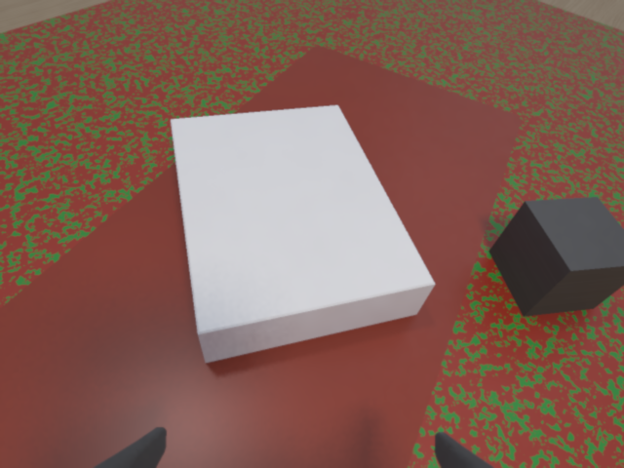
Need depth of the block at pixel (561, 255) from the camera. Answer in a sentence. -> The camera is 20.4cm from the block at pixel (561, 255).
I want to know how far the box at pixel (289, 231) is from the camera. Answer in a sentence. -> The depth is 21.4cm.
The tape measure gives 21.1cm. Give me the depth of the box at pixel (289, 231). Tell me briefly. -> From what you told me, 21.1cm.
